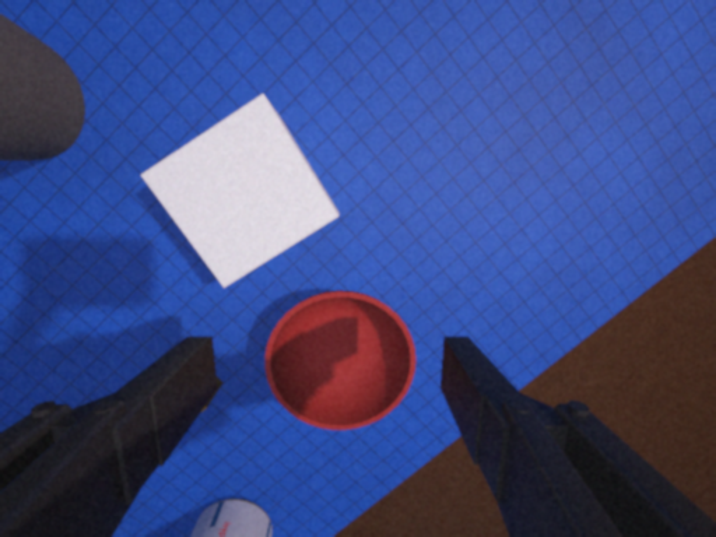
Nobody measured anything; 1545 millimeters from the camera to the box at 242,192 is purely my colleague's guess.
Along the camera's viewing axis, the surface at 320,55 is 174 millimeters out.
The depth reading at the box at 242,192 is 147 millimeters.
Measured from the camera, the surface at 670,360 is 1317 millimeters away.
